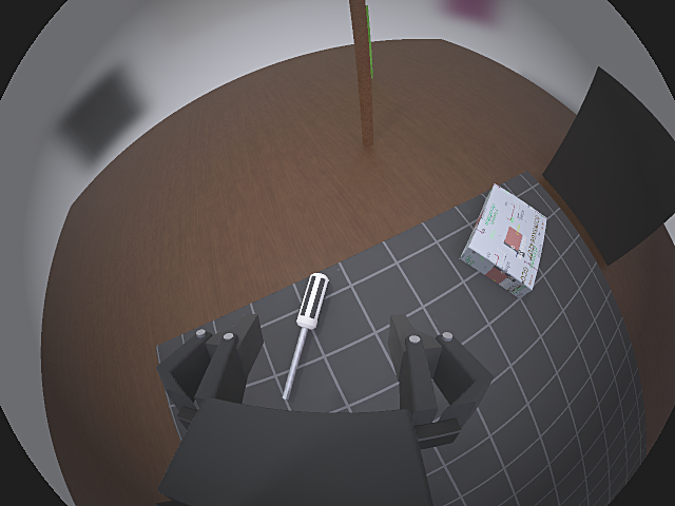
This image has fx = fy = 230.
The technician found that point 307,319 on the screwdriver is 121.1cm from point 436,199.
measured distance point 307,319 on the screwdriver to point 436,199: 121.1cm
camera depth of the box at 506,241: 21.2cm
